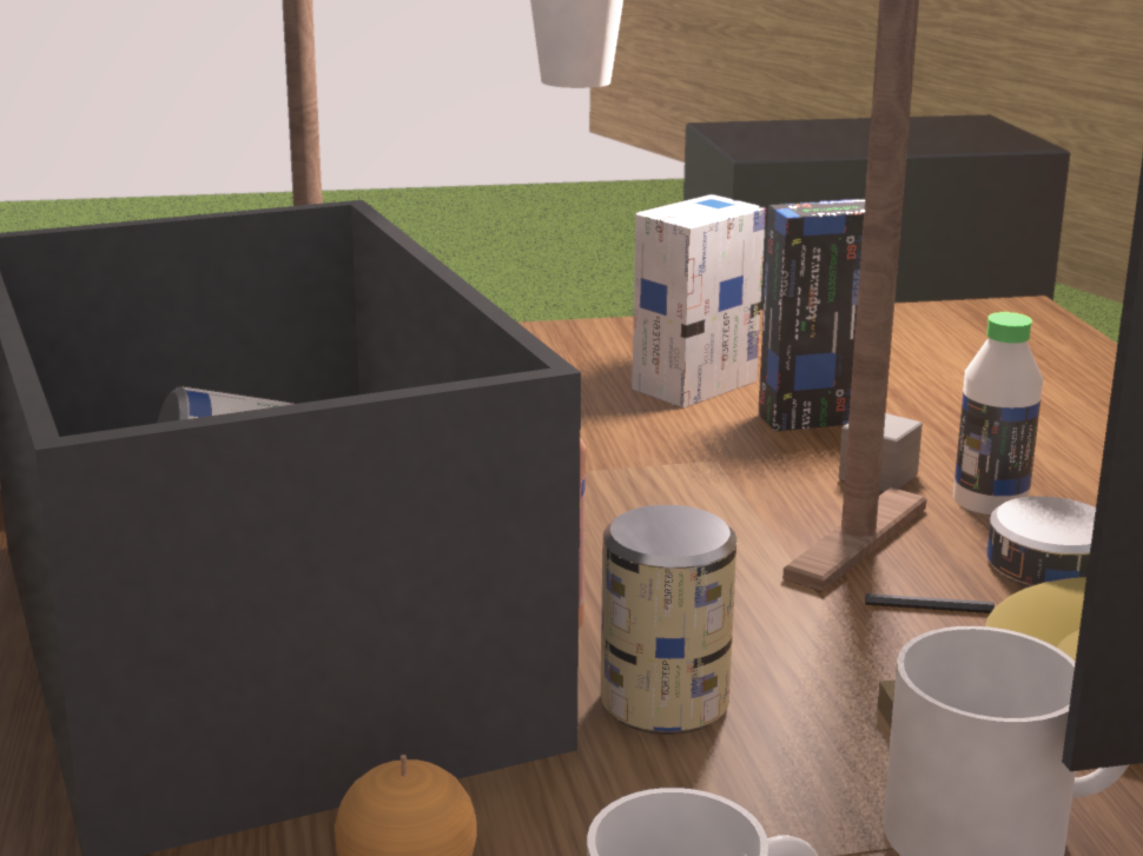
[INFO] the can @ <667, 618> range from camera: 86.8 cm
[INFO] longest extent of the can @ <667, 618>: 12.6 cm
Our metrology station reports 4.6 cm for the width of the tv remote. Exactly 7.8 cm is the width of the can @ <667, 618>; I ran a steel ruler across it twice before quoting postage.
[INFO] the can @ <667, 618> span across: 7.8 cm
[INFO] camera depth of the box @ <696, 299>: 146.1 cm
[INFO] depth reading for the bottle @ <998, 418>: 125.1 cm
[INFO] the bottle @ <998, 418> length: 16.1 cm
